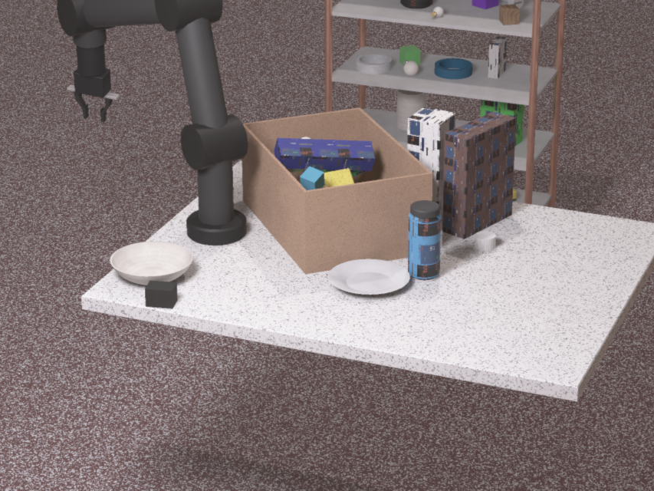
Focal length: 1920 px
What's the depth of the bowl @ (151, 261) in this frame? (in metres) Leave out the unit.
3.69
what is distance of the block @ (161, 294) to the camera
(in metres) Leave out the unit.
3.52
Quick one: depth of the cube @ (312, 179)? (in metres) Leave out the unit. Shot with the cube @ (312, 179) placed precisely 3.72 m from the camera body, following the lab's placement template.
3.72
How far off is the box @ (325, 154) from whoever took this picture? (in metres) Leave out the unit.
3.82
